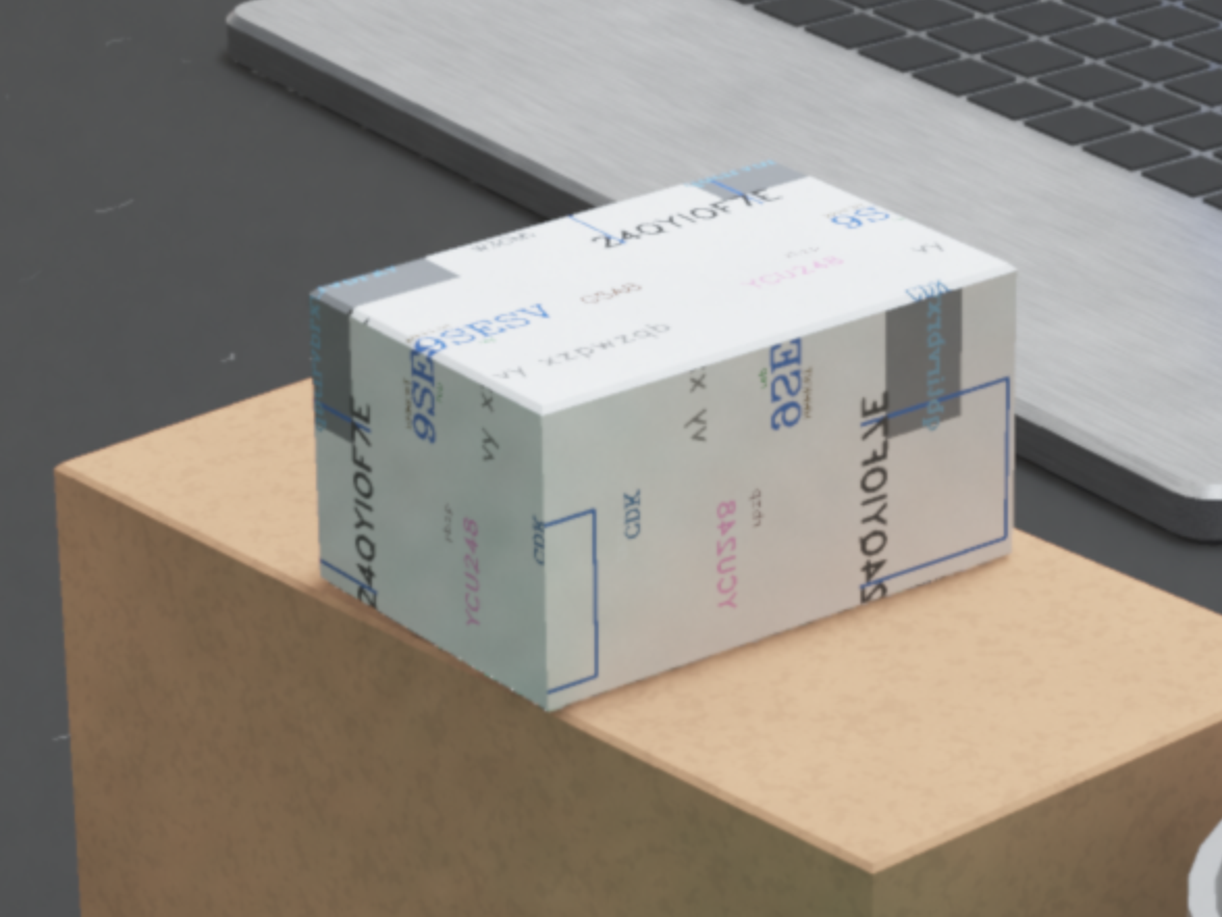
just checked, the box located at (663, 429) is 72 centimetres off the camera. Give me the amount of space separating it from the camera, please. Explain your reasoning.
Depth: about 72.0 cm, as given
There's nothing to calculate: the depth is 72.0 cm.
